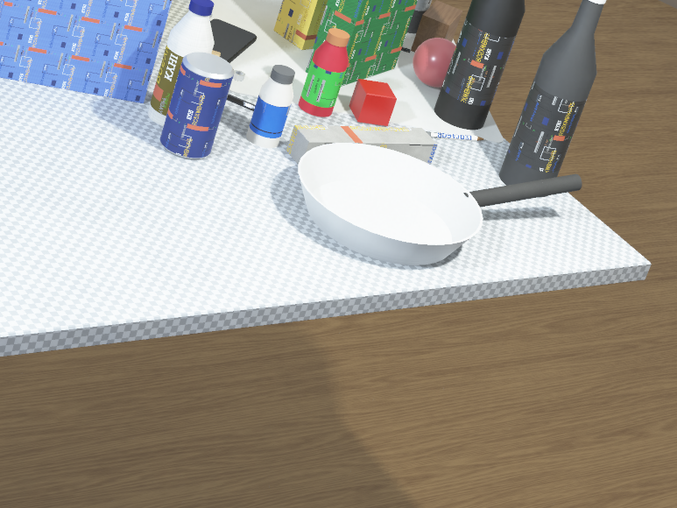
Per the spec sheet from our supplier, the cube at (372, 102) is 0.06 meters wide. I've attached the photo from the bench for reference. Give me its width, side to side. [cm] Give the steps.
Real span = 6.0 cm (given)
Answer: 6.0 cm
